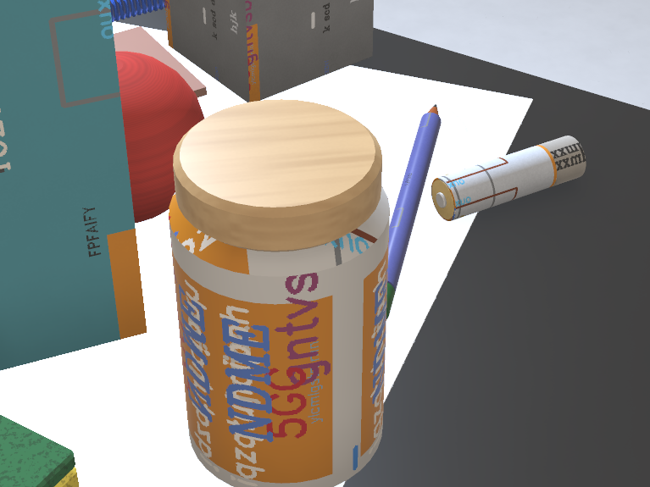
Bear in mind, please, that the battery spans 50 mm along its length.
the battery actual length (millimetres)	50
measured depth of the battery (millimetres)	397
